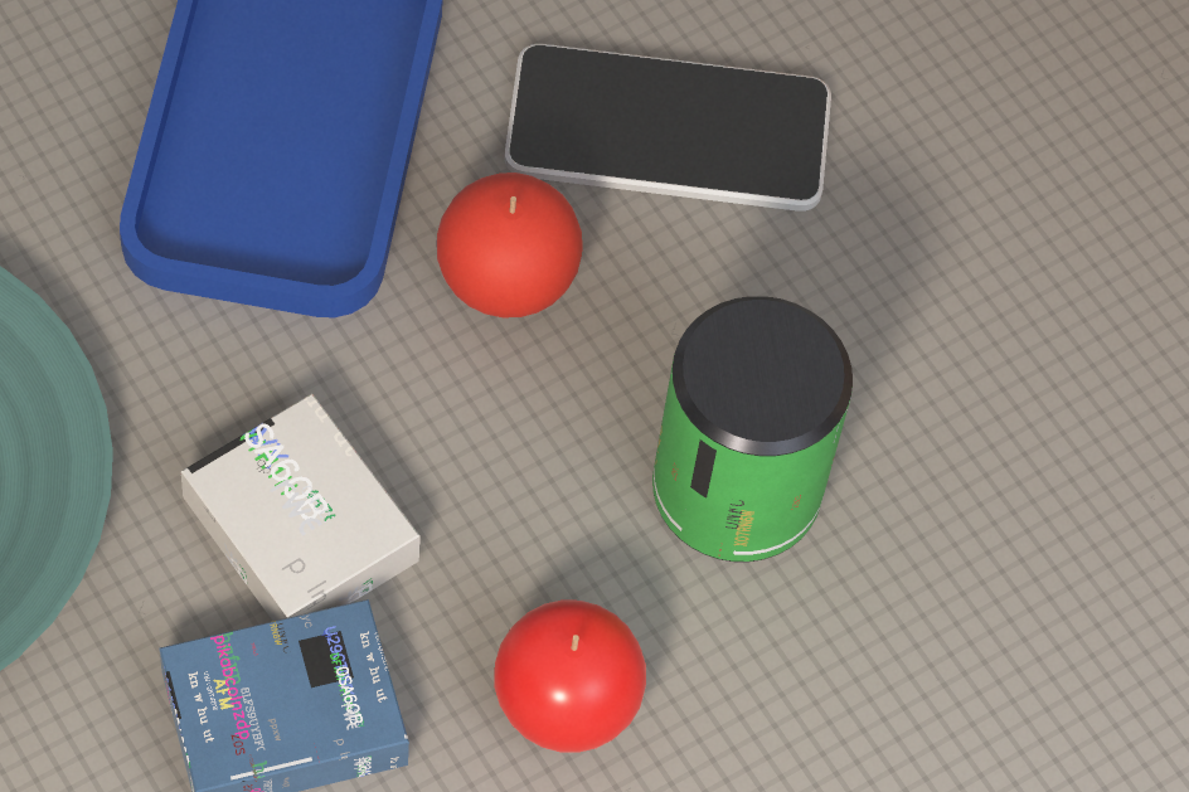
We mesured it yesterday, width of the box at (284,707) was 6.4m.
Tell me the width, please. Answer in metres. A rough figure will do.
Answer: It looks closer to 0.1m, so I'd double-check that 6.4m.
